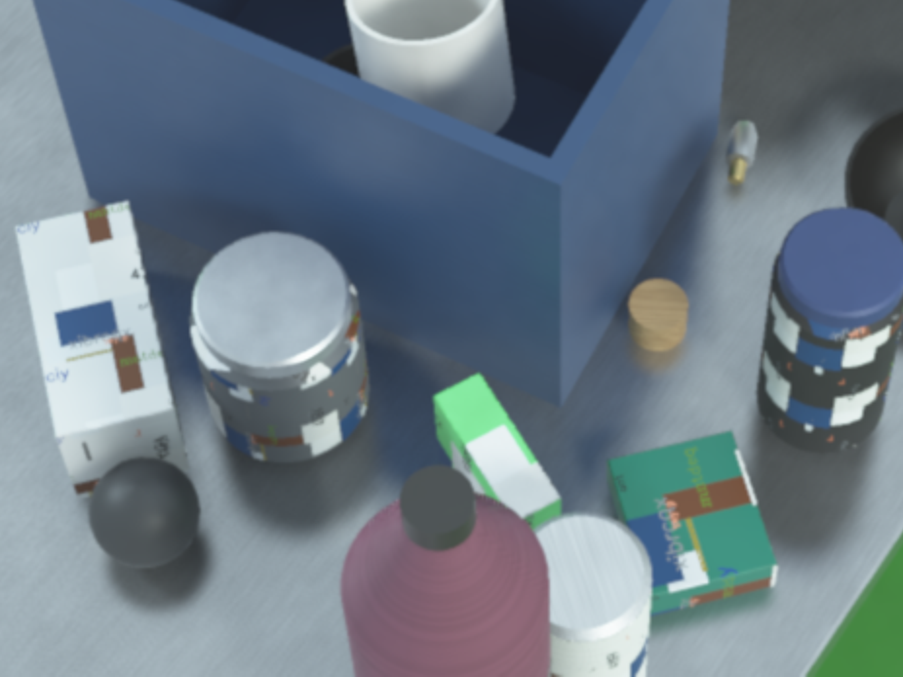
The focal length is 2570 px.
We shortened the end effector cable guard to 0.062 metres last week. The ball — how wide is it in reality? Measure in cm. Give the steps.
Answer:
Depth ≈ 130.6 cm
Edges: (88, 512), (199, 512)
Span in pixels = 199 − 88 = 111 px
True span = depth × span in pixels ÷ focal length = 130.6 × 111 ÷ 2570 = 5.6 cm
